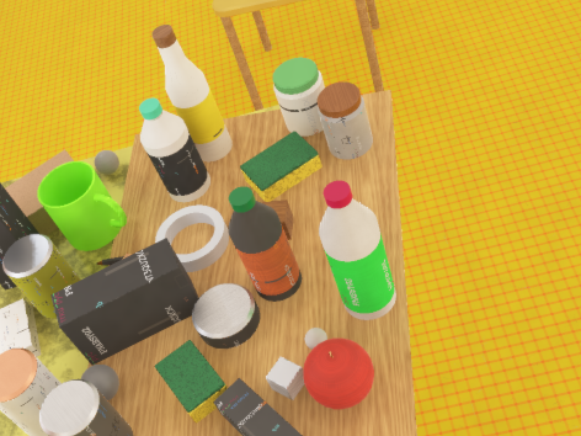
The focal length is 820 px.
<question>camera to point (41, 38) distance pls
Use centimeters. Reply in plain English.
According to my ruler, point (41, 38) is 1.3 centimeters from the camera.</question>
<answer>I think there's been a mix-up: it looks like 331.8 centimeters, not 1.3 centimeters.</answer>
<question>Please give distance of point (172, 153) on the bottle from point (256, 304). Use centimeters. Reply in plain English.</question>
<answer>Somewhere around 26.1 centimeters.</answer>
